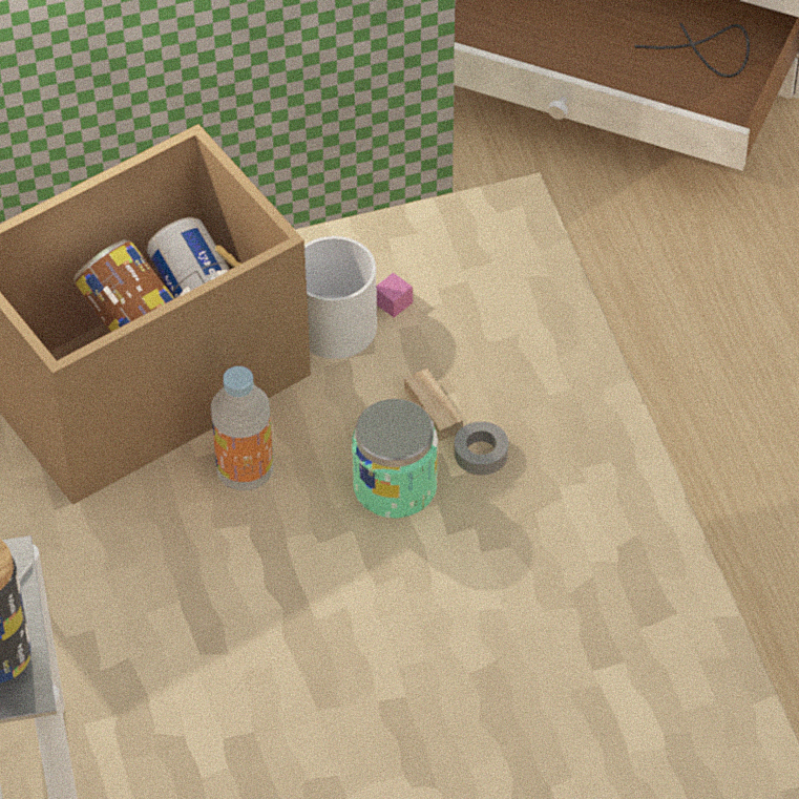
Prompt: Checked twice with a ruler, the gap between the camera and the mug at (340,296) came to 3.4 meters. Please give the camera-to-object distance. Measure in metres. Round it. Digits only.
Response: 3.4

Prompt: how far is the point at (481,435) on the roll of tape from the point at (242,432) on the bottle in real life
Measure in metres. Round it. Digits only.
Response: 0.3

